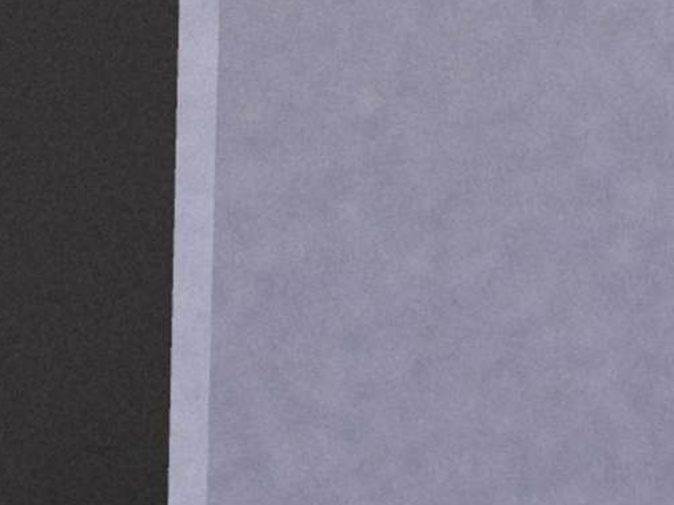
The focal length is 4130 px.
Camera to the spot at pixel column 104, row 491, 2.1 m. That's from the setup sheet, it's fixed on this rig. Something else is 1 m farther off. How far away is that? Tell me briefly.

Going by the figure you gave, it's 3.1 m.

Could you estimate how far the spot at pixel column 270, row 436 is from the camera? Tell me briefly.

1.93 m from the camera.

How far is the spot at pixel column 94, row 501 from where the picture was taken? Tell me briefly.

It's 2.1 m away.

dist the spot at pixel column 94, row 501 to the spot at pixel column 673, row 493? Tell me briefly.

It comes to 0.3 m.

